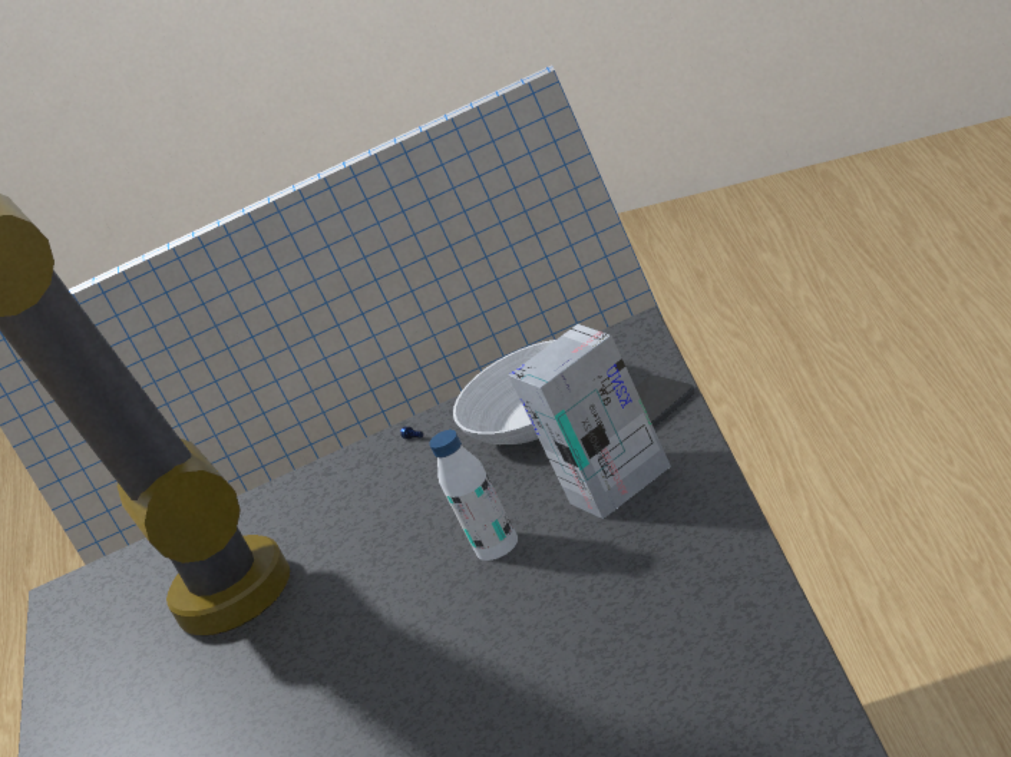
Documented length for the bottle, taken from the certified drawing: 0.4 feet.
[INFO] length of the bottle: 0.4 feet
